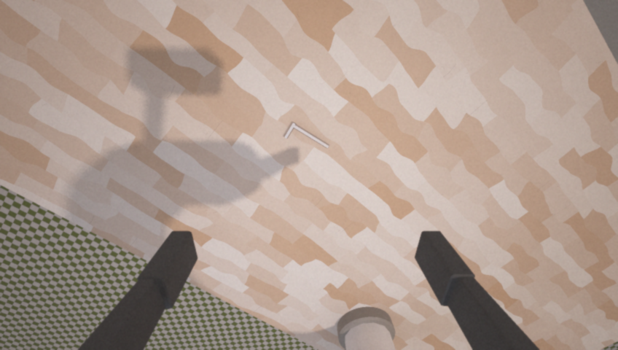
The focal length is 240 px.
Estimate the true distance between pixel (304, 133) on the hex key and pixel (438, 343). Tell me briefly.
Close to 43.9 centimeters.
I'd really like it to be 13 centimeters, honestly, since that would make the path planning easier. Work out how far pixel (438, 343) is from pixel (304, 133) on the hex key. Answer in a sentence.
I'd say 43.9 centimeters.
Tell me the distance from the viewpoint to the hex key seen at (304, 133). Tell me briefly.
Somewhere near 26.2 centimeters.
